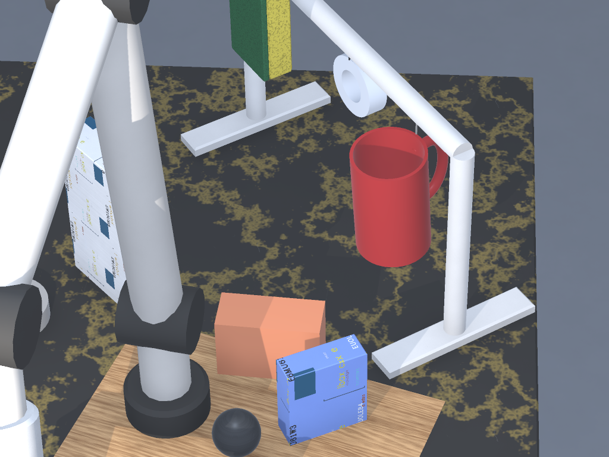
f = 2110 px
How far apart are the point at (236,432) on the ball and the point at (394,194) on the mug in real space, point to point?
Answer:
roughly 0.8 feet
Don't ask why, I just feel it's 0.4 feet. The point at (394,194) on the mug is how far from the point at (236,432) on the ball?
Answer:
roughly 0.8 feet
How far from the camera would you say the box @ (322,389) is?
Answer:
roughly 5.9 feet
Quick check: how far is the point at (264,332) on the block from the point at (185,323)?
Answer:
roughly 0.4 feet
